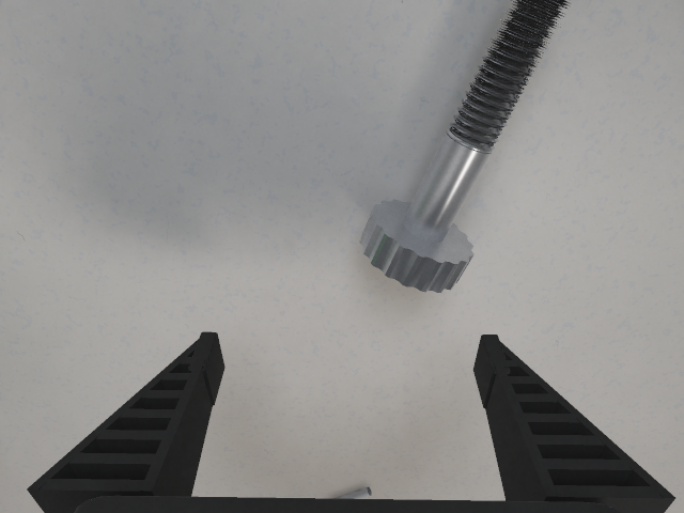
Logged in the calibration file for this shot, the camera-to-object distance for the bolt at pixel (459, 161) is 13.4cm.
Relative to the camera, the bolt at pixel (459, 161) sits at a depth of 13.4cm.
